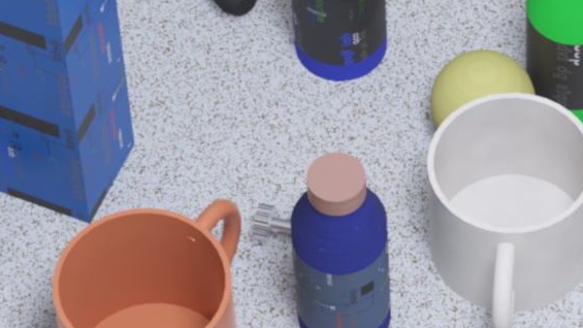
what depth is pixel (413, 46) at The depth is 2.35 m.
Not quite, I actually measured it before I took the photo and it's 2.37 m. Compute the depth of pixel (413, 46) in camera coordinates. 2.37 m from the camera.
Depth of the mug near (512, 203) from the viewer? The camera is 2.3 m from the mug near (512, 203).
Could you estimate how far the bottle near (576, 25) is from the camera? Depth: 2.26 m.
